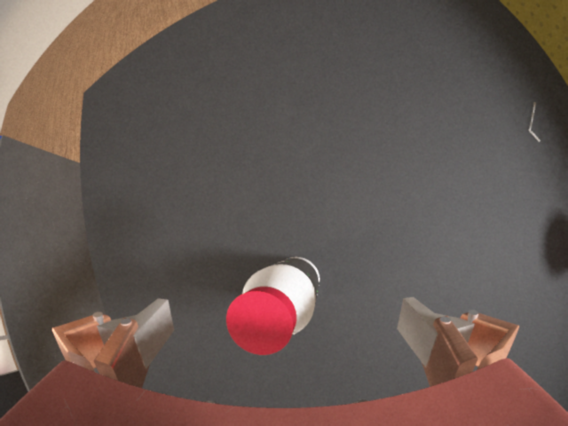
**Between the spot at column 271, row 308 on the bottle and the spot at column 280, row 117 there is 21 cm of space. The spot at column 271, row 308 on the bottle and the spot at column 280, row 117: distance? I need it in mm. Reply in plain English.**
The distance from the spot at column 271, row 308 on the bottle to the spot at column 280, row 117 is 210 mm.

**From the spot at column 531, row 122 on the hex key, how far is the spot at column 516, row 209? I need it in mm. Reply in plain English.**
The segment joining the spot at column 531, row 122 on the hex key and the spot at column 516, row 209 has a length of 134 mm.

